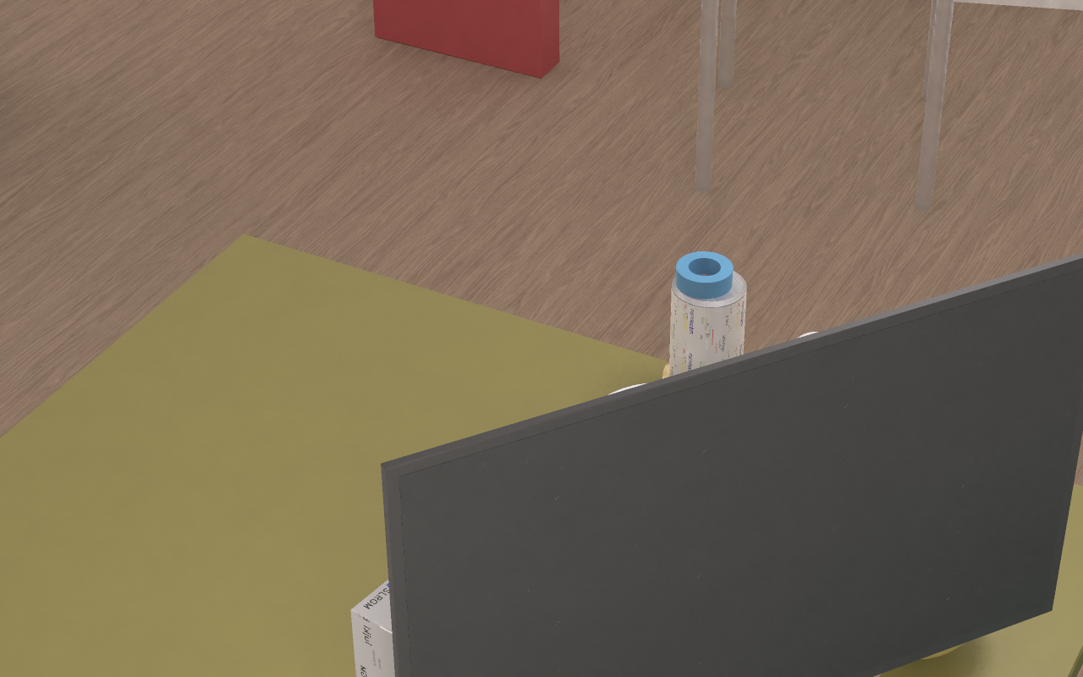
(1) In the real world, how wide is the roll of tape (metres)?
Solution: around 0.05 m
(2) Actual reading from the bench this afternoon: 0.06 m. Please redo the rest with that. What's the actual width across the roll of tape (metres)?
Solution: 0.06 m
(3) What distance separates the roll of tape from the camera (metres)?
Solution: around 2.33 m
